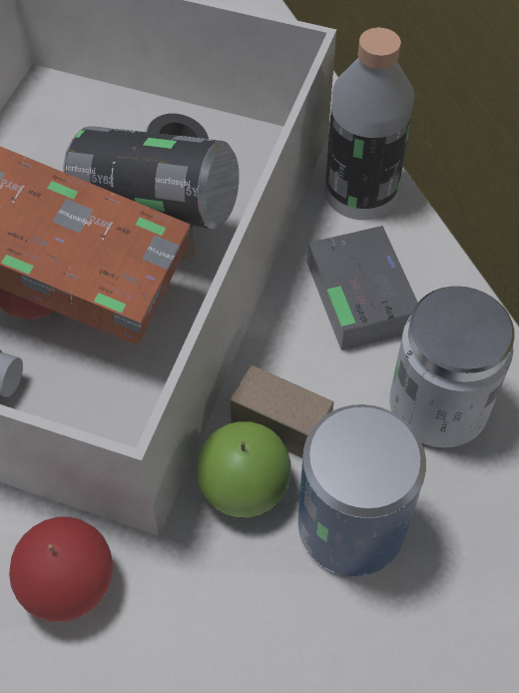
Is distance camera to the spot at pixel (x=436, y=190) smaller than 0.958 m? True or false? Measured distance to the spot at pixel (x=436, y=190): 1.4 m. false
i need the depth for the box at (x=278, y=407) 0.659 m
